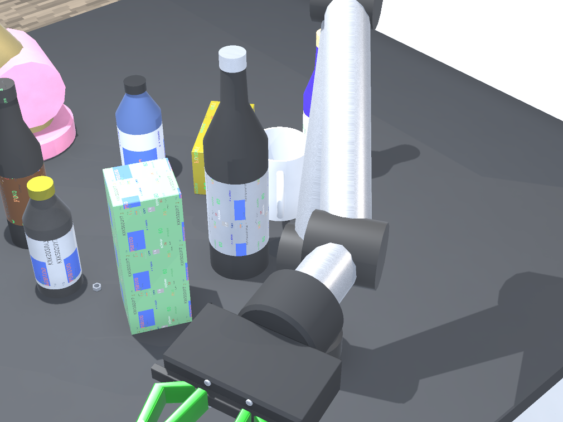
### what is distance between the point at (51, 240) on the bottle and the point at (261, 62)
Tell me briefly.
Roughly 638 mm.

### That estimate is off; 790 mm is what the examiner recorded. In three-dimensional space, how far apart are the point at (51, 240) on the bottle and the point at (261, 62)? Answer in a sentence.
You said it's 790 mm.

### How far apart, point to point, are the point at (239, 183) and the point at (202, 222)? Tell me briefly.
245 mm

